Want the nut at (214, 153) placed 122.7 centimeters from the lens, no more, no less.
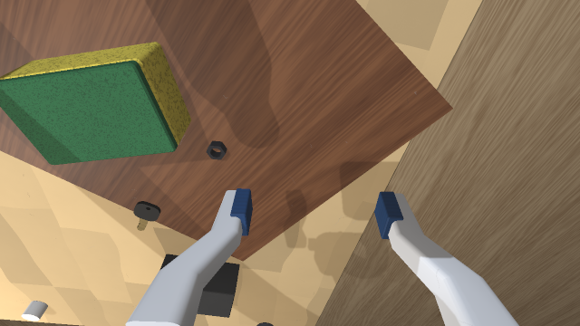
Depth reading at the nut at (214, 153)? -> about 22.5 centimeters
